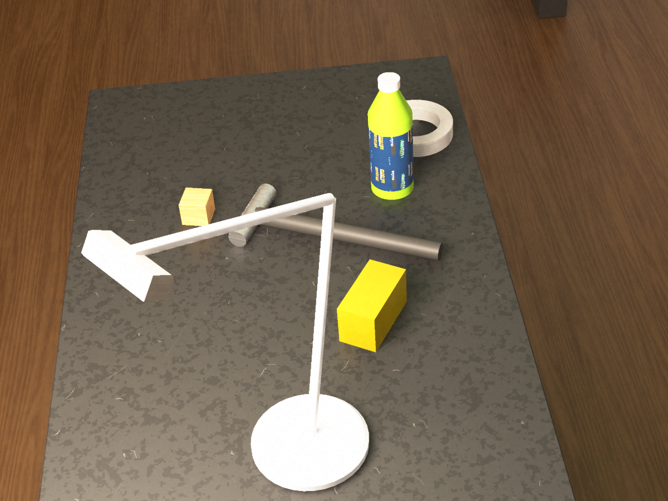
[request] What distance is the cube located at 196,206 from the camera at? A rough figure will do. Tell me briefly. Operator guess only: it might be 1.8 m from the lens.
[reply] Around 1.7 m.
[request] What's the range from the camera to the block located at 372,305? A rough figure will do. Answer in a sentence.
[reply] It's roughly 1.5 m from the lens.
